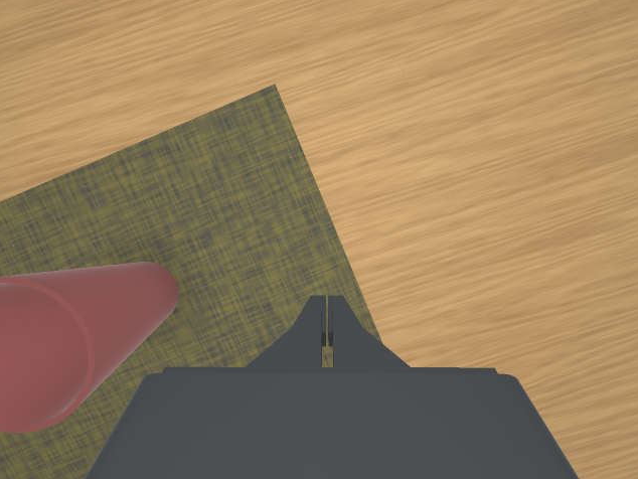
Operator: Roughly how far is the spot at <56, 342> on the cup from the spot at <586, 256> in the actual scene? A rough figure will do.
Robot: 42 centimeters
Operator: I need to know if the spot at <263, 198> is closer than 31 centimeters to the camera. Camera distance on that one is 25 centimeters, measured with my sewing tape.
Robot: yep
